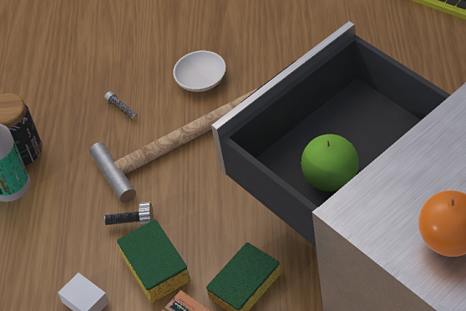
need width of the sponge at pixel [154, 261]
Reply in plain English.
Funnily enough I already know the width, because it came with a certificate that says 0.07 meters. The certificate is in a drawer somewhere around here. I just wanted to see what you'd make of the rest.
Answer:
The sponge at pixel [154, 261] has a width of 0.07 meters.
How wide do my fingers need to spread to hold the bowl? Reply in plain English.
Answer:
Measured across, the bowl comes to 0.09 meters.
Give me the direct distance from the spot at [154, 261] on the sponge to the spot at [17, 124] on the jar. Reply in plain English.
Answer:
The vector from the spot at [154, 261] on the sponge to the spot at [17, 124] on the jar has a length of 0.33 meters.
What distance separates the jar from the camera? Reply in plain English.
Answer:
The depth of the jar is 1.64 meters.
